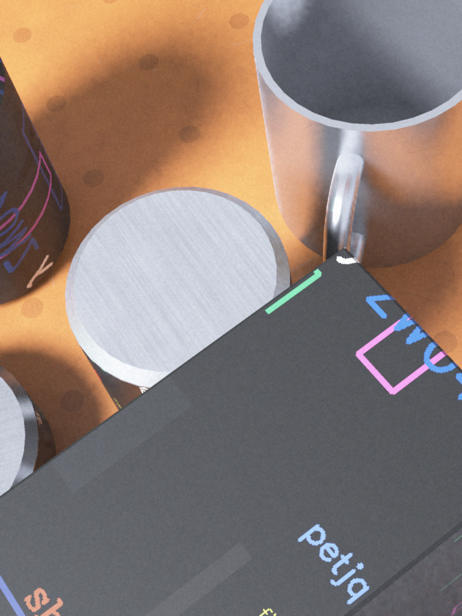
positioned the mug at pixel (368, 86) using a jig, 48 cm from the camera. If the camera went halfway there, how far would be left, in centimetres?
24 centimeters.

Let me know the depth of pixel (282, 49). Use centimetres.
42.8 centimeters.

